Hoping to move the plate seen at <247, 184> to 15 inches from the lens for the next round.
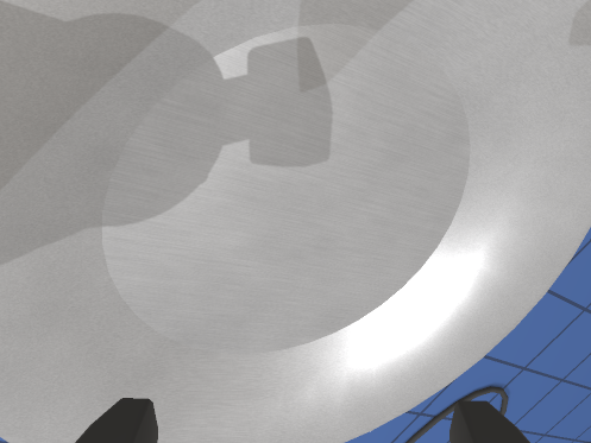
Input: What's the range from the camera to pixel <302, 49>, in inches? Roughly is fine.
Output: Depth: 6 inches.
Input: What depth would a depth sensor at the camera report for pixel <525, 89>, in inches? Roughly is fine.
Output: I'd estimate 7 inches.
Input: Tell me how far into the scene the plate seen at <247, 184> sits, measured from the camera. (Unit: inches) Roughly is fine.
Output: 7 inches or so.
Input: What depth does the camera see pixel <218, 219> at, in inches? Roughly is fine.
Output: 7 inches from the camera.
